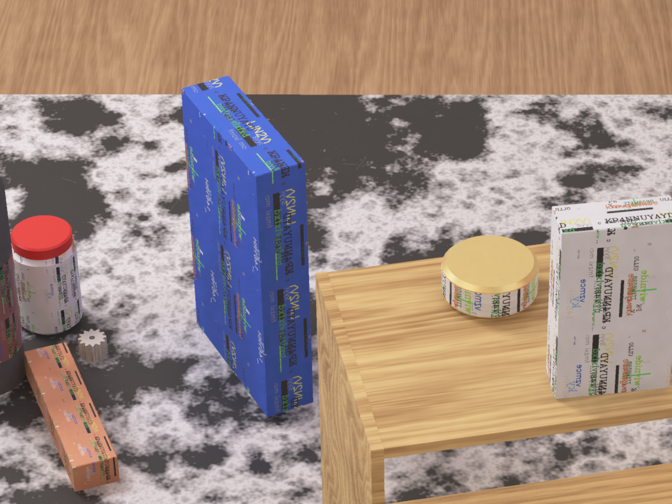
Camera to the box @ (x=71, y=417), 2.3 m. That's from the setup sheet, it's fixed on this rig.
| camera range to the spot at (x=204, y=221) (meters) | 2.3 |
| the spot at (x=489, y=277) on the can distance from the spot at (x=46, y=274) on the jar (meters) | 0.6 |
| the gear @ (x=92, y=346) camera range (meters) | 2.4 |
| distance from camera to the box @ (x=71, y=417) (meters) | 2.3 |
